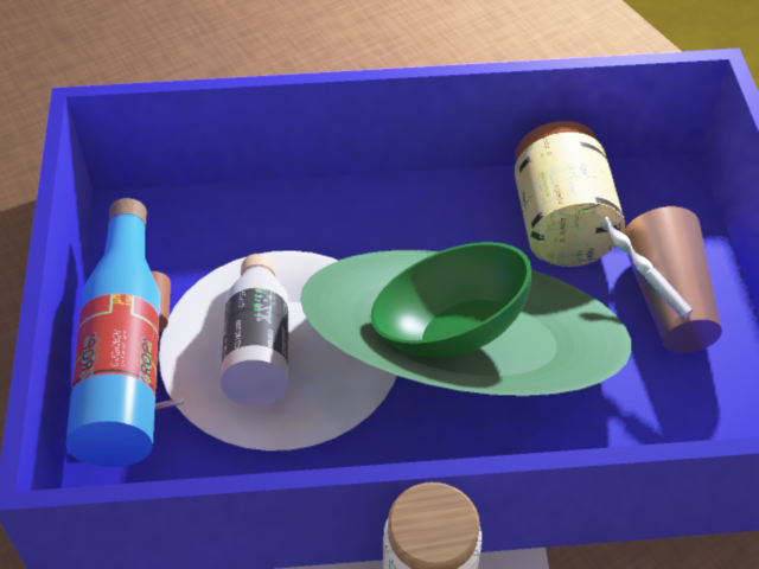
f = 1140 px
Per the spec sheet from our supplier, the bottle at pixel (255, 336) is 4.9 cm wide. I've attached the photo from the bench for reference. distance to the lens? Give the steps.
Actual size = 4.9 cm (from the question)
Opposite edges: (224, 330), (287, 330)
Apparent size = 287 − 224 = 63 px
Distance from the camera = focal length × actual size / apparent size = 1140 × 4.9 / 63 = 88.7 cm
